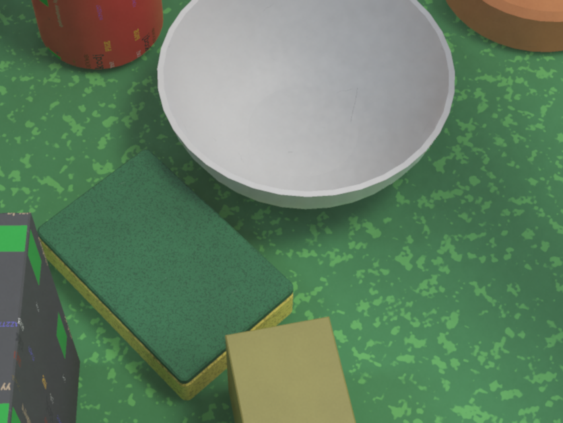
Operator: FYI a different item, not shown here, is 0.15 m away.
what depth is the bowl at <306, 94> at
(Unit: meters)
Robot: That's 0.664 m.
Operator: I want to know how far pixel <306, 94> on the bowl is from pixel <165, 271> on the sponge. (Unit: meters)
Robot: Around 0.148 m, point to point.
